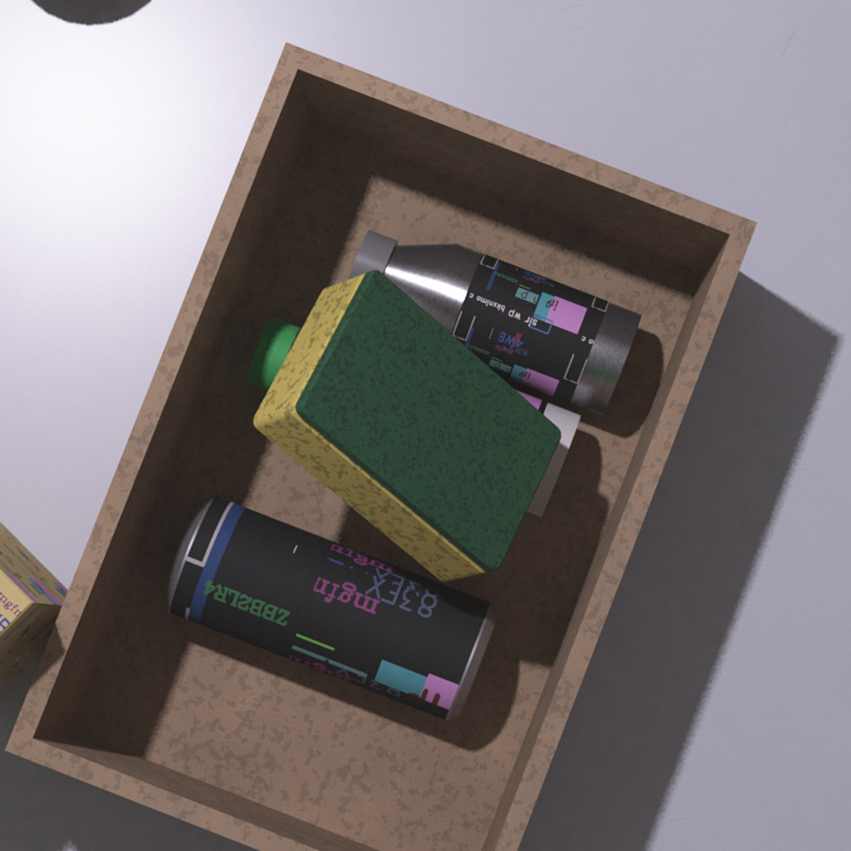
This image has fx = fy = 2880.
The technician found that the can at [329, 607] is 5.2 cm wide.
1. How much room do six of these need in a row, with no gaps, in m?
0.312
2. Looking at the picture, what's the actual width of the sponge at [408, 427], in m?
0.078
